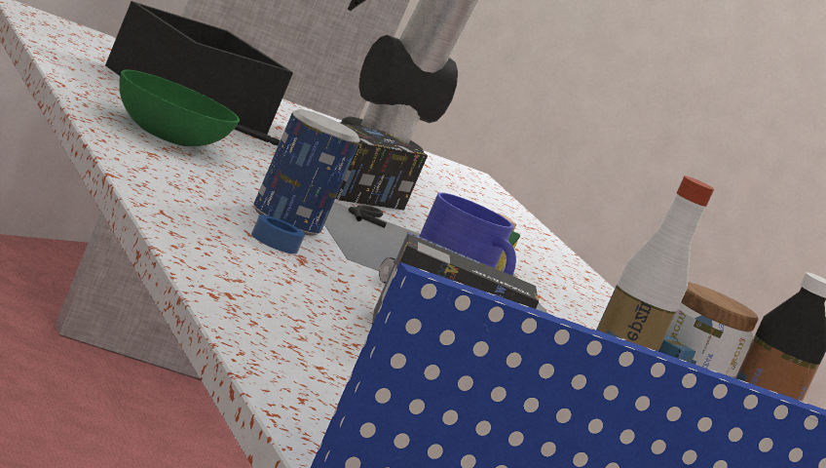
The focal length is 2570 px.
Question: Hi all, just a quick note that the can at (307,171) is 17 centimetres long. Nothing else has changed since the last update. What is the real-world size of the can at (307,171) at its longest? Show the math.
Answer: Physical size = 17.0 cm (given)
There's nothing to calculate: the length is 17.0 cm.
